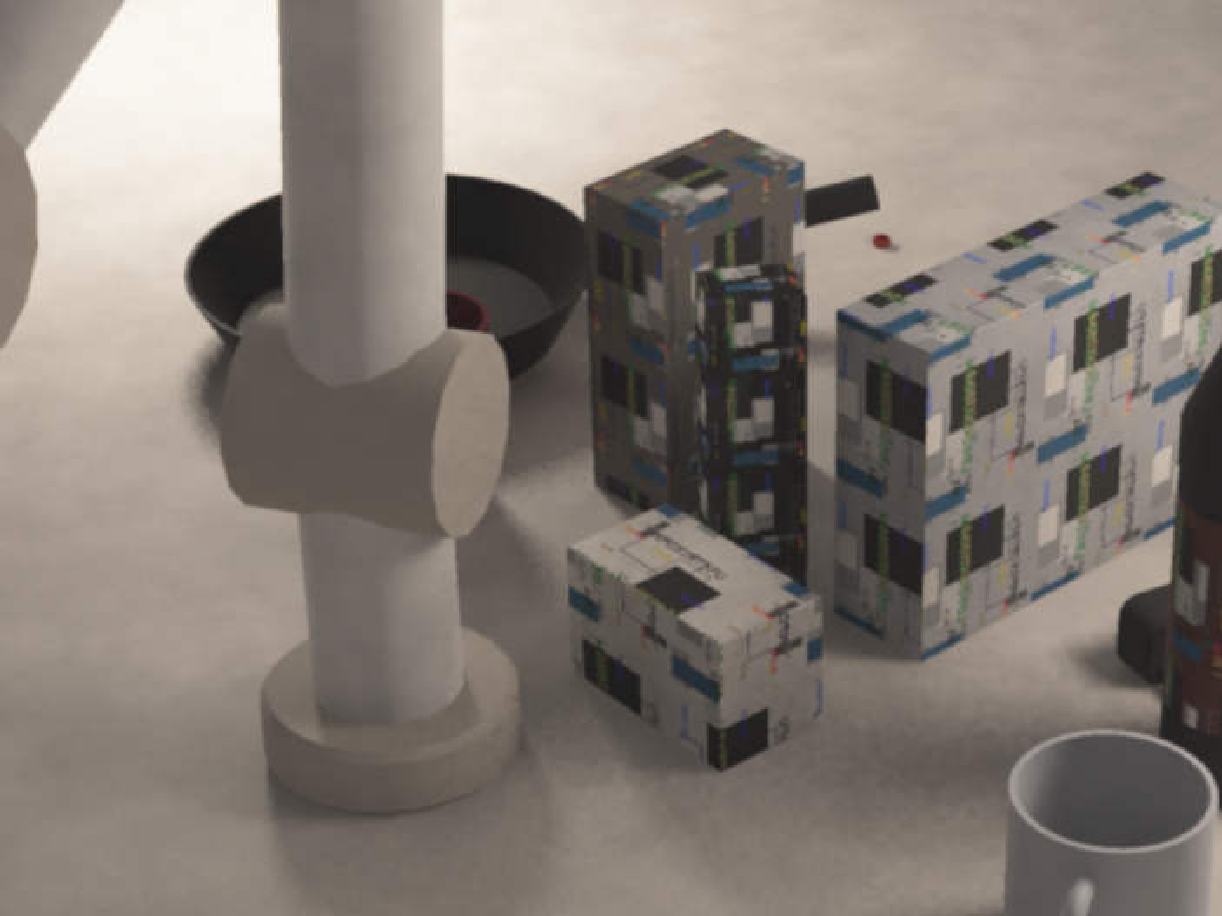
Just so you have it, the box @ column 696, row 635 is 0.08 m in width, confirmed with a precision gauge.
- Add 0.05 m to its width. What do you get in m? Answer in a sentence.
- That would be 0.13 m.
